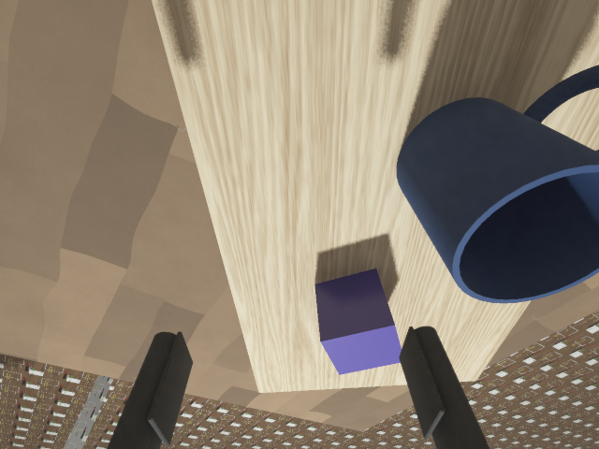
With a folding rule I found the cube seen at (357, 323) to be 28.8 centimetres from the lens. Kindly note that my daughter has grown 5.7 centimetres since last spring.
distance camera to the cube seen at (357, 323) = 28.8 centimetres
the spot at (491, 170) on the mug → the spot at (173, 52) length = 20.7 centimetres
